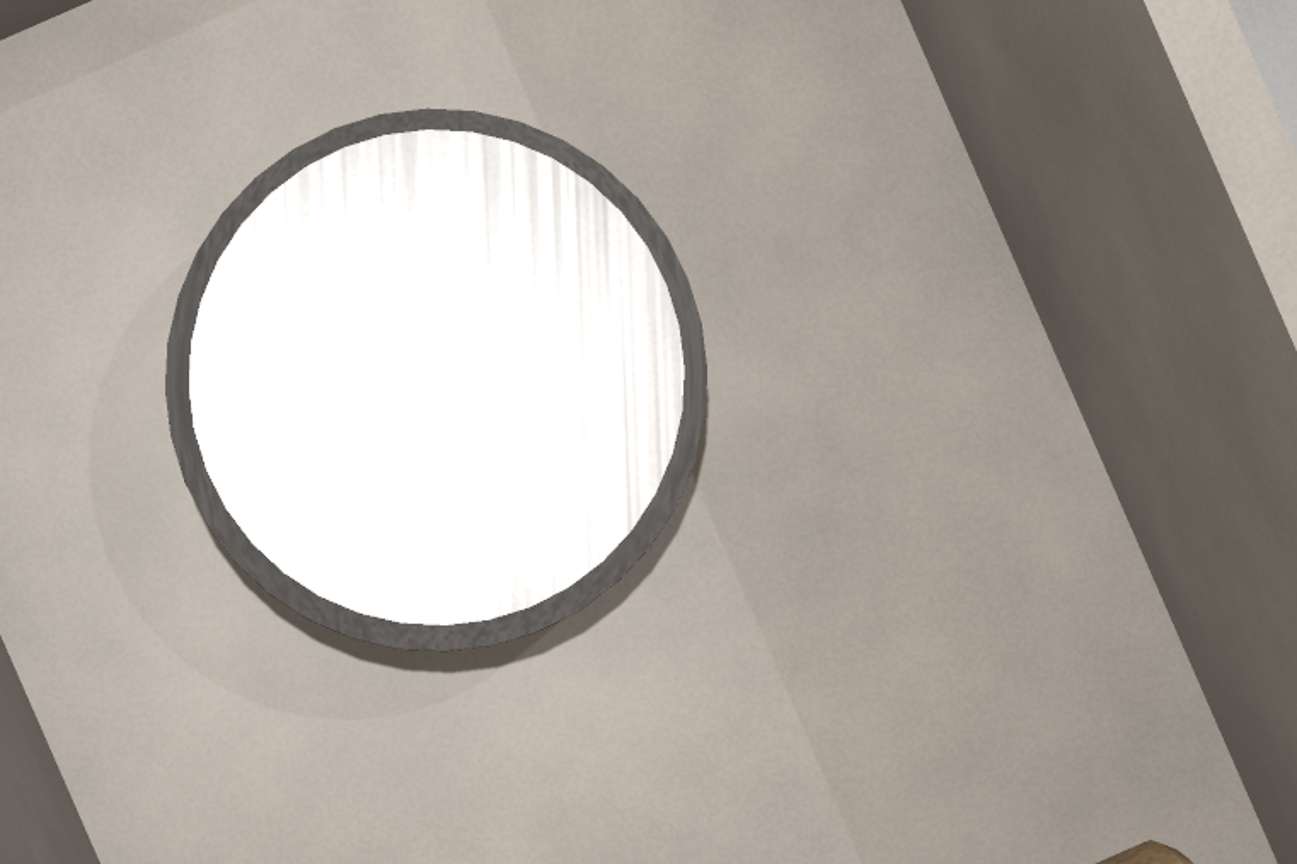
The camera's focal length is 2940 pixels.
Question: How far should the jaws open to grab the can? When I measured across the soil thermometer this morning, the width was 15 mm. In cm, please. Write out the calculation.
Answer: Distance from the camera ~ 45.8 cm
Edges: (166, 380), (706, 380)
Span in the image = 706 - 166 = 540 px
Physical span = distance from the camera * span in the image / focal length = 45.8 * 540 / 2940 = 8.4 cm
